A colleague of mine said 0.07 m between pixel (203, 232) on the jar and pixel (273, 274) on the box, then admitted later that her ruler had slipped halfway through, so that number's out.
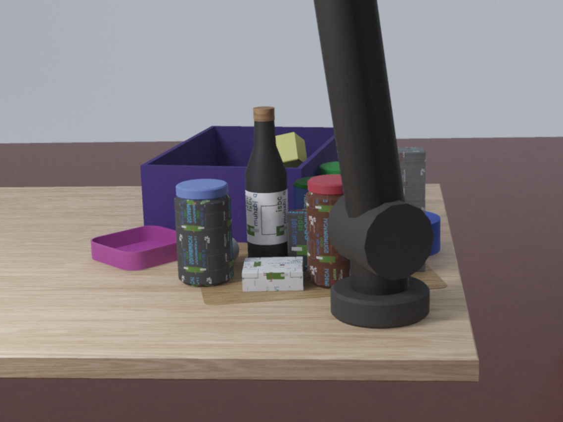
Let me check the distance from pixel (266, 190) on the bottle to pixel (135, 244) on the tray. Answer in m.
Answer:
0.29 m or so.
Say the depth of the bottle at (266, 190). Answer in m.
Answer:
The camera is 1.53 m from the bottle at (266, 190).
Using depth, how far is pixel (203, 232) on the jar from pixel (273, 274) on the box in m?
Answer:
The distance is about 0.11 m.
